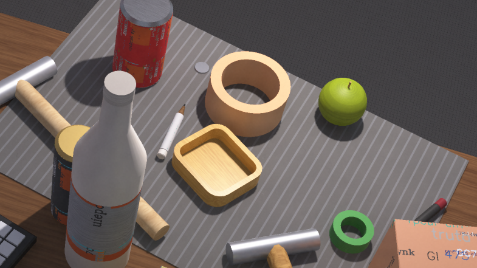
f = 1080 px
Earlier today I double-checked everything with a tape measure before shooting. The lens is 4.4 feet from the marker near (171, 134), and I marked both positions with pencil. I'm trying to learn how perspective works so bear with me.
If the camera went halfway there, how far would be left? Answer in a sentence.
That would be 2.2 feet.

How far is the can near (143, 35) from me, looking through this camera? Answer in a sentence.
Along the camera's viewing axis, the can near (143, 35) is 4.3 feet out.

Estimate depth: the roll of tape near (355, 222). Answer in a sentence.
Measured from the camera, the roll of tape near (355, 222) is 4.3 feet away.

